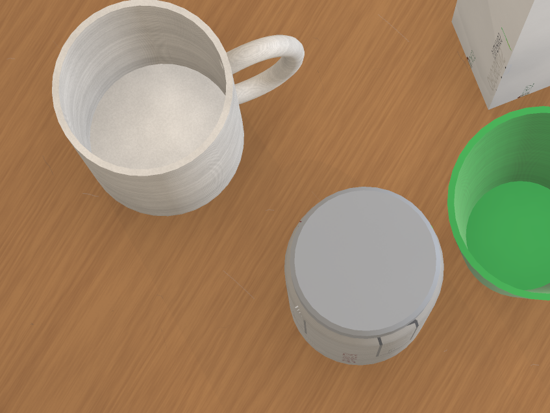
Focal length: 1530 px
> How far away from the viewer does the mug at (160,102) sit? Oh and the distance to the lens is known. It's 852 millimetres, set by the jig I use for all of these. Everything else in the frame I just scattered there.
852 millimetres
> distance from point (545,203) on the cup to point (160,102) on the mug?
approximately 220 millimetres
